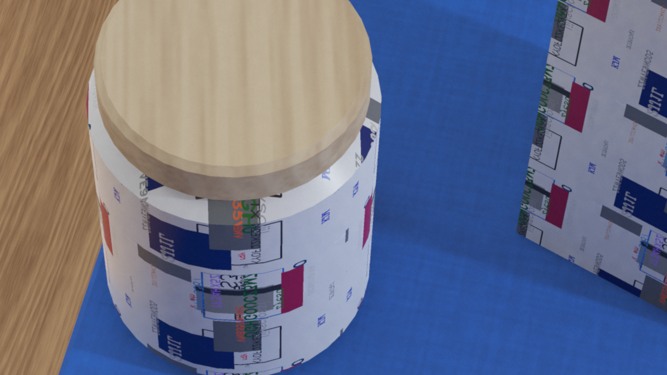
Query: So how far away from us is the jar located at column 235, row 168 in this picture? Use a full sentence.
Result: The depth at the jar located at column 235, row 168 is 21.9 in.
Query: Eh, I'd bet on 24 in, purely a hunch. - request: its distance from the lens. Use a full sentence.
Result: The jar located at column 235, row 168 has a depth from the camera of 21.9 in.
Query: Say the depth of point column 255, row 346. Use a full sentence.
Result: Point column 255, row 346 has a depth from the camera of 24.7 in.
